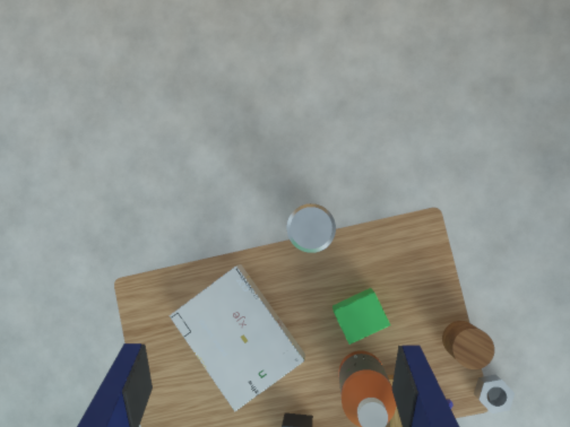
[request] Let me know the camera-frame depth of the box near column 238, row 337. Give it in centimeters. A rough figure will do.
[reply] 56
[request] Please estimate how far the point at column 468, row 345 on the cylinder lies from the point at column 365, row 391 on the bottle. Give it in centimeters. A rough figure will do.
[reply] 15
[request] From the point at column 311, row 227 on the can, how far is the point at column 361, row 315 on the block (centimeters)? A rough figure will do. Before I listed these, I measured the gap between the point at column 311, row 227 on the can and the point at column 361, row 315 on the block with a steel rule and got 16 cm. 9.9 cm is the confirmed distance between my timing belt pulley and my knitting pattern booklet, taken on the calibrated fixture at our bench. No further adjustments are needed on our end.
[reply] 16
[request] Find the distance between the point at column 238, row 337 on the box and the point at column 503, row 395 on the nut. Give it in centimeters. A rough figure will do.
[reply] 36
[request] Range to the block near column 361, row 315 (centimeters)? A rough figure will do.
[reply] 55
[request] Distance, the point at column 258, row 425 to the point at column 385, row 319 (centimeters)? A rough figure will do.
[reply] 24
